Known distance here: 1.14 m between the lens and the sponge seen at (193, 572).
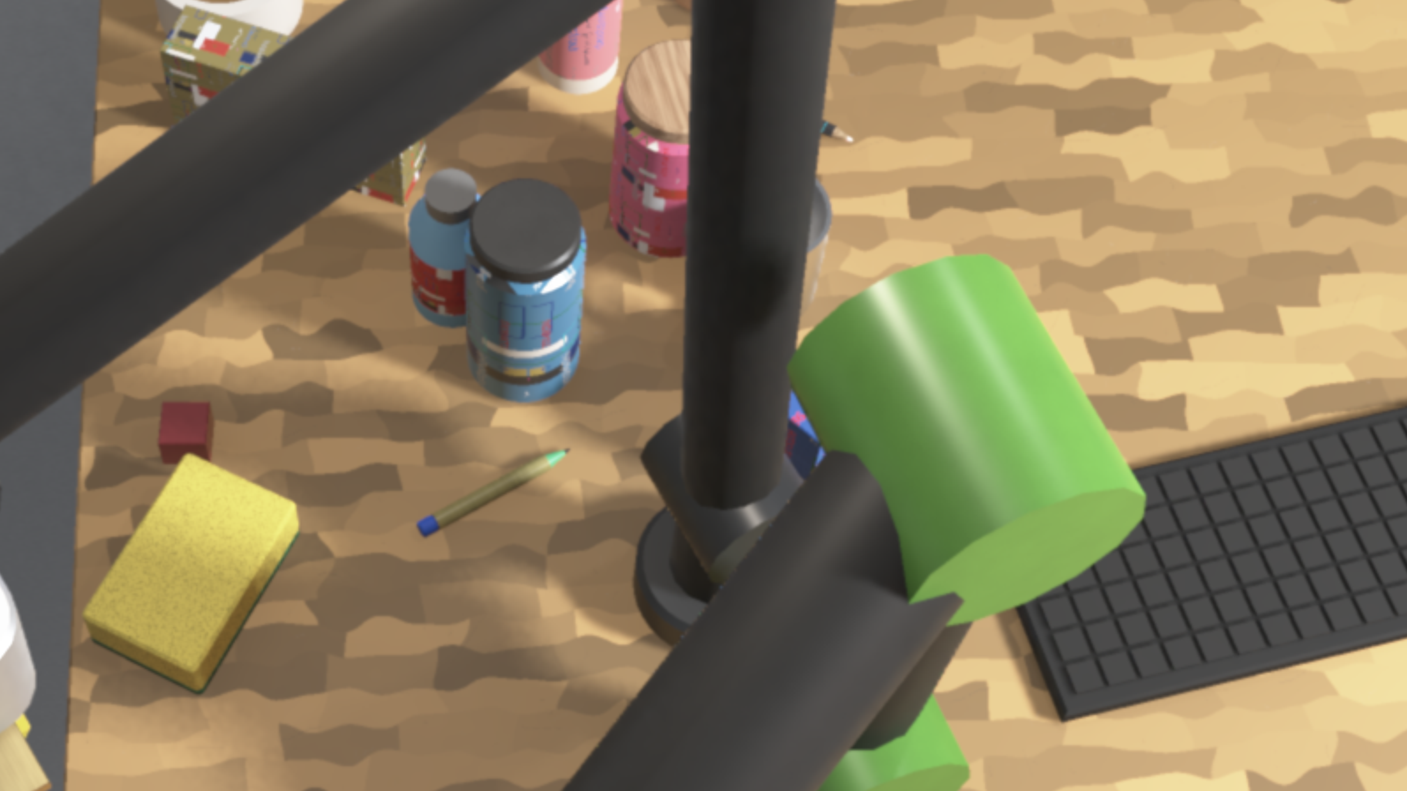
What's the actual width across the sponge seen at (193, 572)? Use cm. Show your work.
Distance from the camera ≈ 114.0 cm (your figure)
Edge pixels: (132, 536), (254, 608)
Span in the image = √((254 − 132)² + (608 − 536)²) = 142 px
Focal length ≈ 2250 px
True span = distance from the camera × span in the image ÷ focal length = 114.0 × 142 ÷ 2250 = 7.2 cm
